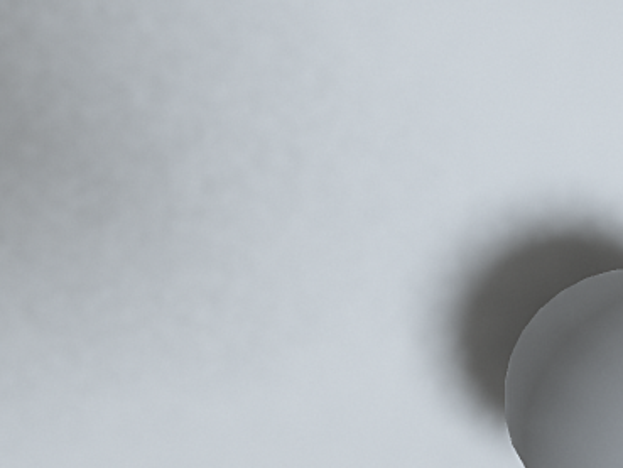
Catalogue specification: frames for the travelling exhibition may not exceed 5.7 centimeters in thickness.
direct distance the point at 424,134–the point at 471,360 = 3.9 centimeters
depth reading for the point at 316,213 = 17.6 centimeters
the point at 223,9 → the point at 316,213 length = 3.5 centimeters
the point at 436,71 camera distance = 17.2 centimeters
